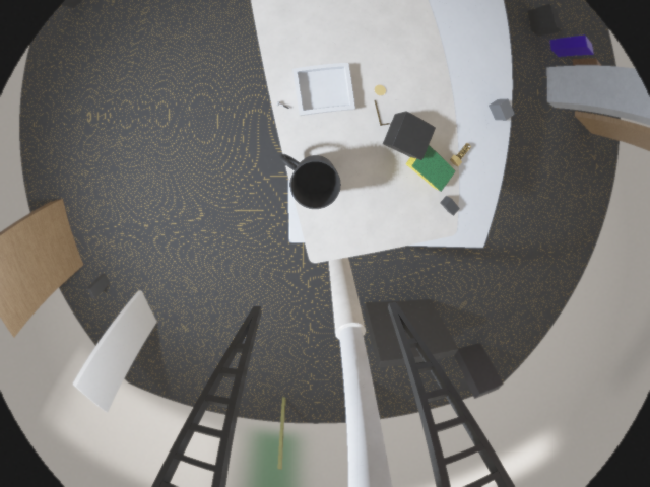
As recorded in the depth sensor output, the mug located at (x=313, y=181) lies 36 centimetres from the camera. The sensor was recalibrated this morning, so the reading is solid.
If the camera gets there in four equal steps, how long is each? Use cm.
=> 9 centimetres
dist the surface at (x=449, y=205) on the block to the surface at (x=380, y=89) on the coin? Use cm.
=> ~24 centimetres
